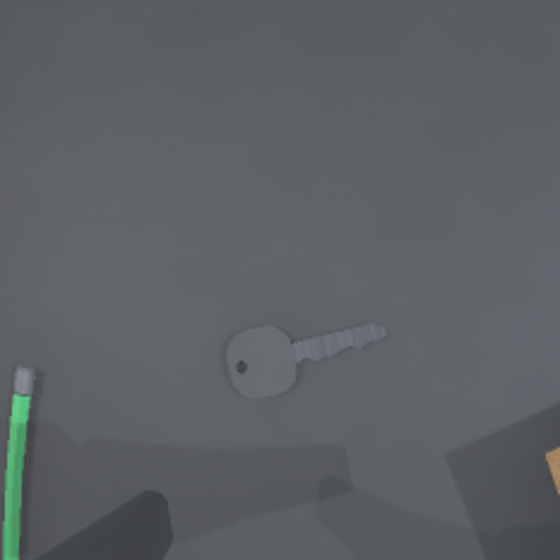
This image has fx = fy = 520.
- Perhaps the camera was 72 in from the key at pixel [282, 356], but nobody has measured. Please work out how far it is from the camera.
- approx. 6 in
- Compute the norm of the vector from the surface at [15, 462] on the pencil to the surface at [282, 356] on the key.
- approx. 5 in
